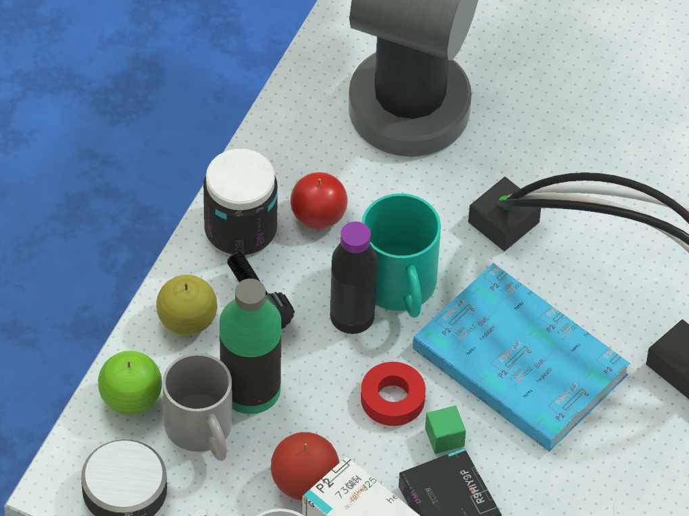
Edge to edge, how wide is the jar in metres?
0.08
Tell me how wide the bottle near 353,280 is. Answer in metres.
0.05
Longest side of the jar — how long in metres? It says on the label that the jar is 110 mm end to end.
0.11
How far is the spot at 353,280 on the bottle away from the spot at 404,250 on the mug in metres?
0.15
